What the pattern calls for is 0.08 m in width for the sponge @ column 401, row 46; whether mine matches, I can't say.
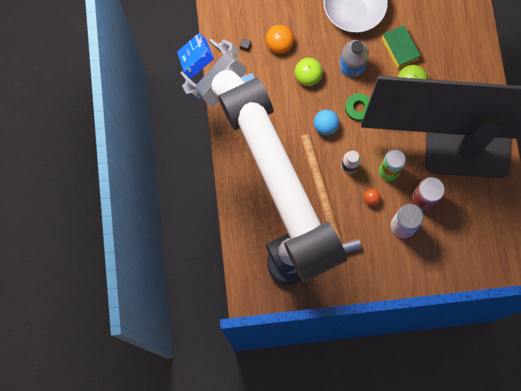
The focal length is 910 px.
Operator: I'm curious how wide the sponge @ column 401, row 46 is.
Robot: 0.07 m
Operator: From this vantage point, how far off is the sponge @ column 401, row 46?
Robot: 2.43 m
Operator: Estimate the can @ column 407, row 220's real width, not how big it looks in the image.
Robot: 0.06 m
